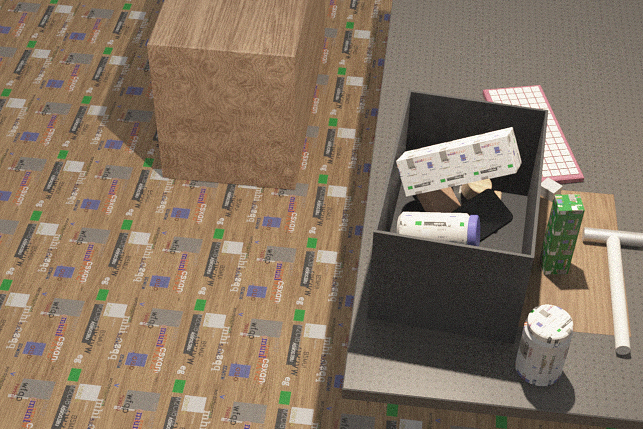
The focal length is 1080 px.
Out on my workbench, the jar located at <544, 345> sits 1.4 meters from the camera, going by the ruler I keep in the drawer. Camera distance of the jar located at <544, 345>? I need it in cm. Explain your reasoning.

Depth ≈ 140.0 cm (your figure)
So the depth is 140.0 cm.
